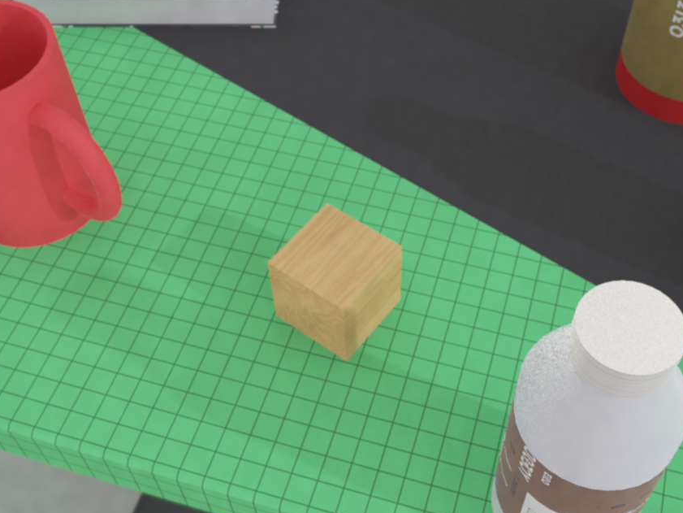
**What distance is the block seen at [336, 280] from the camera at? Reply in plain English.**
The block seen at [336, 280] sits about 36.2 centimetres away.

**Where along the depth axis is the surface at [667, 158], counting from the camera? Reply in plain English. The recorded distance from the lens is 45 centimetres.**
It's 45 centimetres, as stated.

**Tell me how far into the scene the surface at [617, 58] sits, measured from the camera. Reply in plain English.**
49.5 centimetres from the camera.

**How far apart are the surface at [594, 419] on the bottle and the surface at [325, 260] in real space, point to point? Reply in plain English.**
14.5 centimetres

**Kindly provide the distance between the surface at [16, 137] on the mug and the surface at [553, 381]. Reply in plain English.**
I get 24.1 centimetres.

